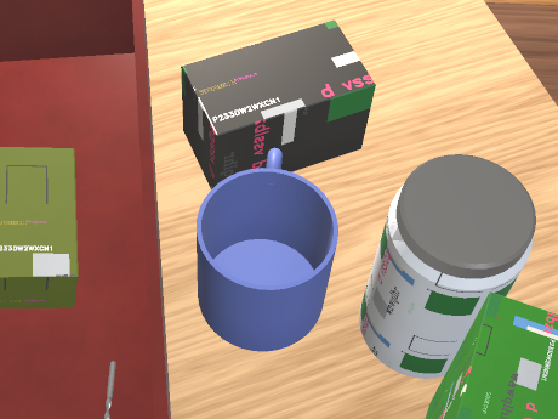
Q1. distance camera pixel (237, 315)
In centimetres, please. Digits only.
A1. 60

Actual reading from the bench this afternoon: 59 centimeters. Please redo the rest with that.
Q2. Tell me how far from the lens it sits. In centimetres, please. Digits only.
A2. 59

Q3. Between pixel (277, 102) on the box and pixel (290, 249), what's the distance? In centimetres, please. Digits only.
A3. 10

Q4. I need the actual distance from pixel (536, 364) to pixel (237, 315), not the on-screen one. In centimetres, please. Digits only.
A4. 19

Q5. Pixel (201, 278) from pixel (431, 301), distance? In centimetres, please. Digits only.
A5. 15

